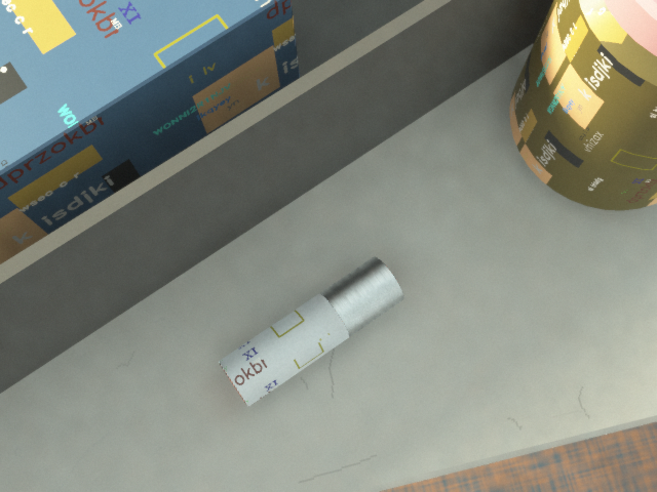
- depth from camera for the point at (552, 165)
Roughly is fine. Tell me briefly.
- Around 0.28 metres.
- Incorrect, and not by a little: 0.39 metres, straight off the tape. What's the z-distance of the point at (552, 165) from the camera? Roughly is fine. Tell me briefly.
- From what you told me, 0.39 metres.
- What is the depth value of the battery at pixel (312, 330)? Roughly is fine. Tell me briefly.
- 0.37 metres.
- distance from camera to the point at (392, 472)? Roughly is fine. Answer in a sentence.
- The depth is 0.37 metres.
